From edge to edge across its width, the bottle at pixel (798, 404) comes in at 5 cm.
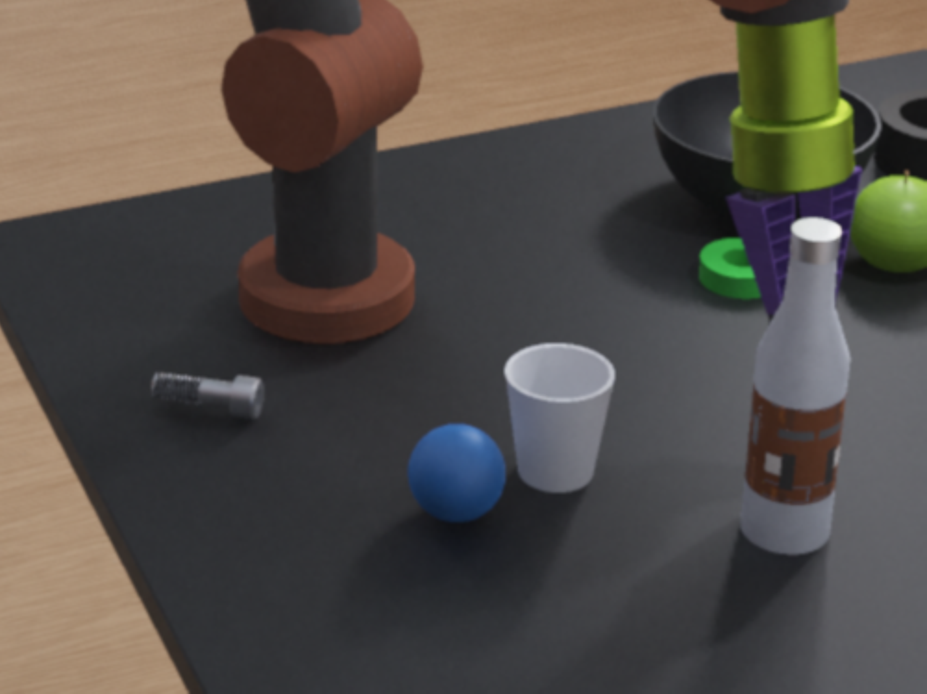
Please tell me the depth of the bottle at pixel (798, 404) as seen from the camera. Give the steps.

Real span = 5.0 cm, as given
Opposite edges: (753, 381), (845, 390)
Span in pixels = sqrt((845 - 753)^2 + (390 - 381)^2) = 92 px
Focal length: about 2170 px
Distance from the camera = focal length * real span / span in pixels = 2170 * 5.0 / 92 = 117.9 cm
